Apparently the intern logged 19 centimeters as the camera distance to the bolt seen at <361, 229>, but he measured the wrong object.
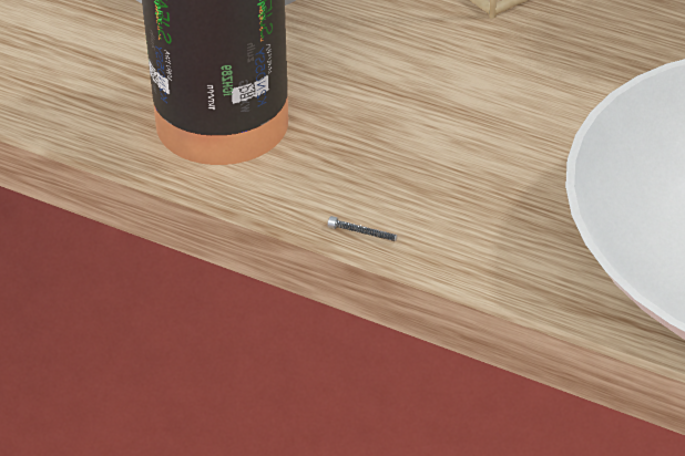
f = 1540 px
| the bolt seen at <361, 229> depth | 57.8 centimeters |
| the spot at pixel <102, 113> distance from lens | 63.3 centimeters |
